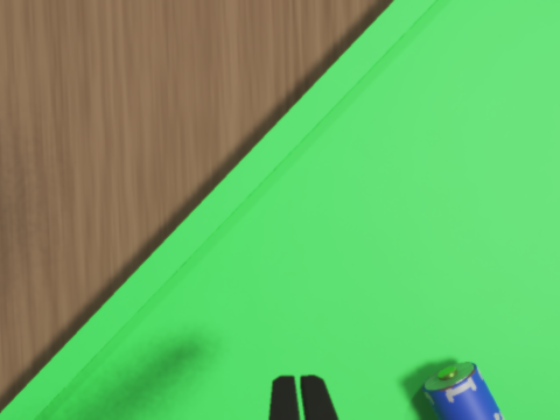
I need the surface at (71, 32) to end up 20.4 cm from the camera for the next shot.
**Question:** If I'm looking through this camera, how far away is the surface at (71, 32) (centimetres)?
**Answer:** 17.2 cm

